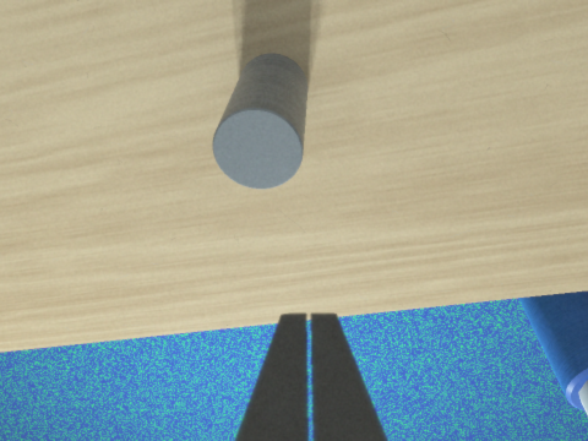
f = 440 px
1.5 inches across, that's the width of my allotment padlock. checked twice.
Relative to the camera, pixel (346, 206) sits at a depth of 12 inches.
